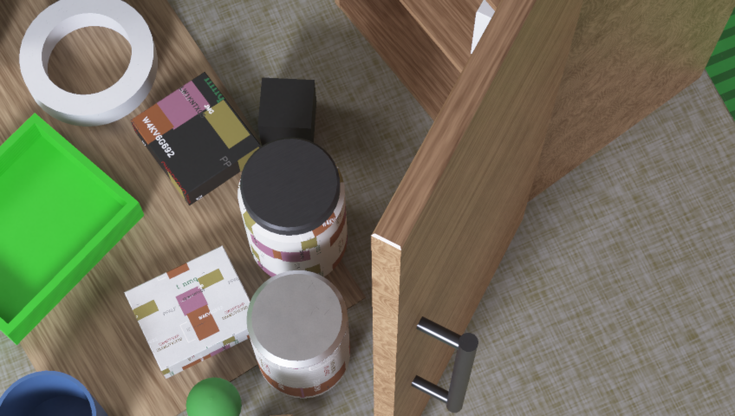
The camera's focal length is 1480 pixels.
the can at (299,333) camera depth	1.075 m.
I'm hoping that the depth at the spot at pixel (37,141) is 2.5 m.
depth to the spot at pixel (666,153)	1.241 m.
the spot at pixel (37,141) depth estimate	1.242 m.
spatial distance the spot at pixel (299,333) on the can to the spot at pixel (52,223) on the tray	0.266 m.
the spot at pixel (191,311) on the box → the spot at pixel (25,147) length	0.209 m.
